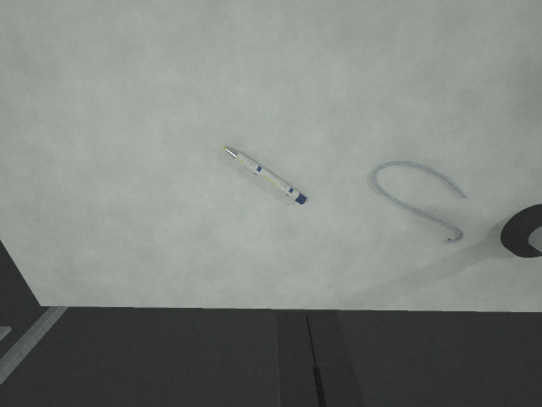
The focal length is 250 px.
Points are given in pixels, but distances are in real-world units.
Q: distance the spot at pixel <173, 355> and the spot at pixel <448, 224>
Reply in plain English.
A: Close to 218.1 centimetres.
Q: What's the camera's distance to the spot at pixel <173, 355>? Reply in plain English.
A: Approximately 192.5 centimetres.
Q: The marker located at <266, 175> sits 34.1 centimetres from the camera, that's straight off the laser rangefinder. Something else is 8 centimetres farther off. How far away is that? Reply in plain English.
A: That would be 42.1 centimetres.
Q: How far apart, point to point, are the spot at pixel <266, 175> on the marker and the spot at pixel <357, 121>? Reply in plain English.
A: I get 13.8 centimetres.
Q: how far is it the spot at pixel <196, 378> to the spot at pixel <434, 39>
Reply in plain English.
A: 256 centimetres
